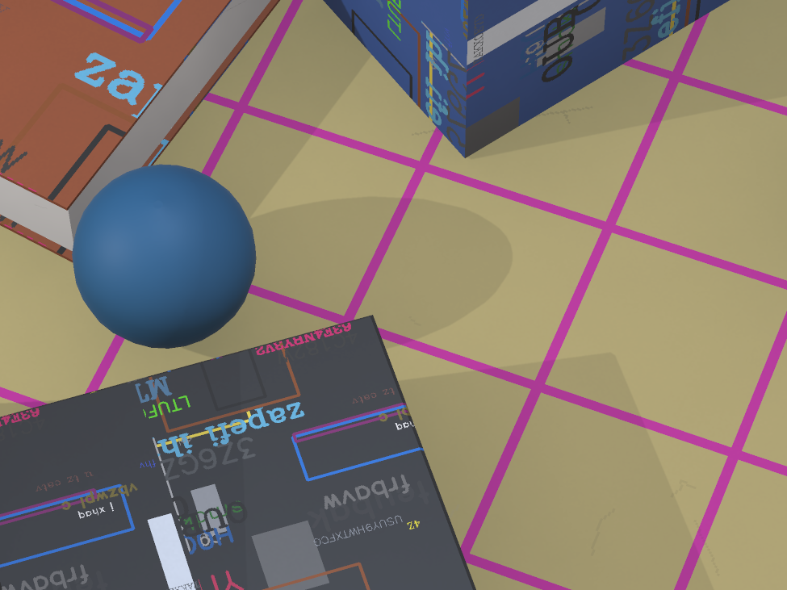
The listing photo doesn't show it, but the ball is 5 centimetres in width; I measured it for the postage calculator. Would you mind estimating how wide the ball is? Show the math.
Physical size = 5.0 cm, as given
No estimate is needed, so the answer is 5.0 cm.
